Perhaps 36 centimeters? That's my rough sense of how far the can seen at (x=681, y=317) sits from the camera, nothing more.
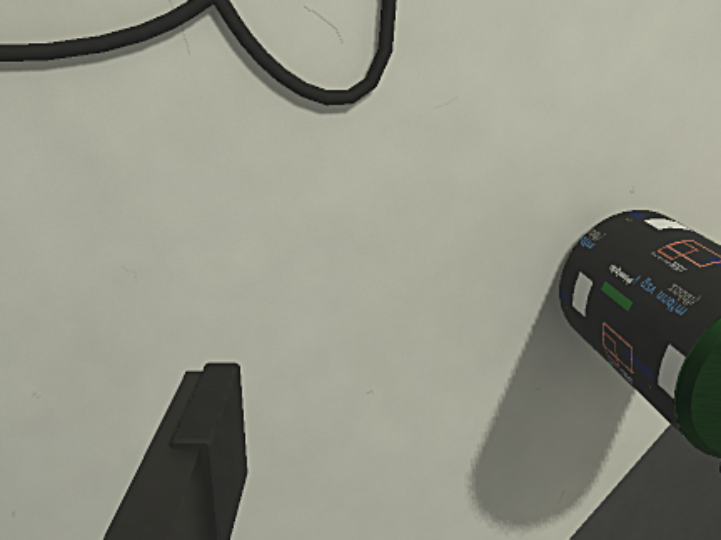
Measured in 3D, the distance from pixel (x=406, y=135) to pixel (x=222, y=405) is 23 centimeters.
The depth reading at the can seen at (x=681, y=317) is 29 centimeters.
